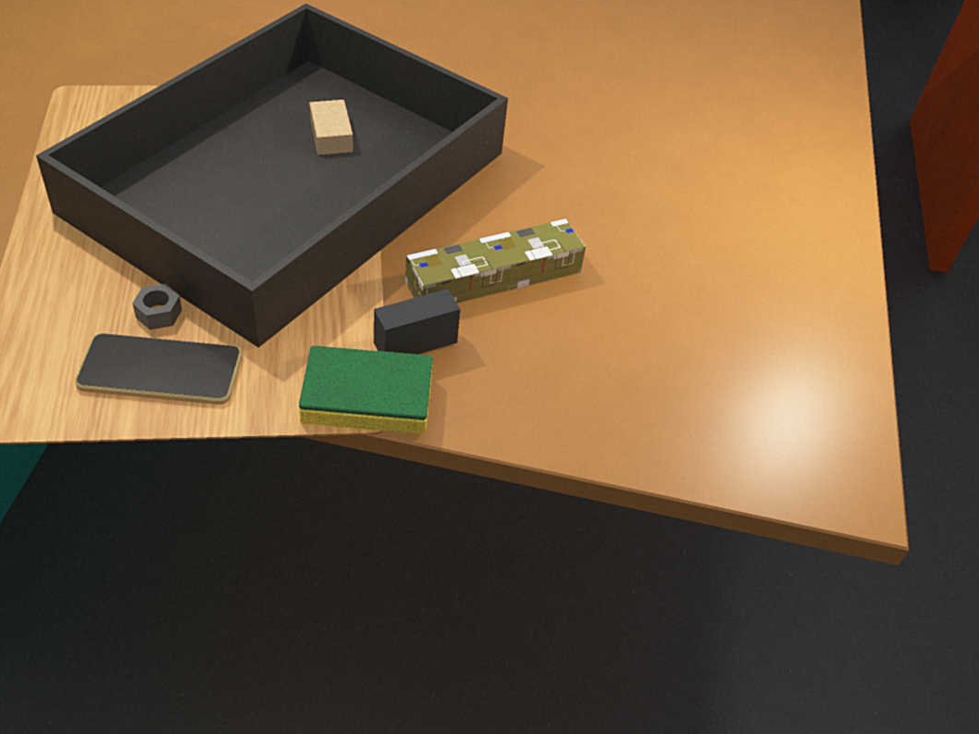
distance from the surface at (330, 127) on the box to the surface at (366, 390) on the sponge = 390 mm
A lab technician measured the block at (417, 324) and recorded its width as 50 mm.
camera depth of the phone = 913 mm
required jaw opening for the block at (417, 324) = 50 mm
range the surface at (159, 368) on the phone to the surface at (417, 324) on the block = 228 mm
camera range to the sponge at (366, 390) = 884 mm
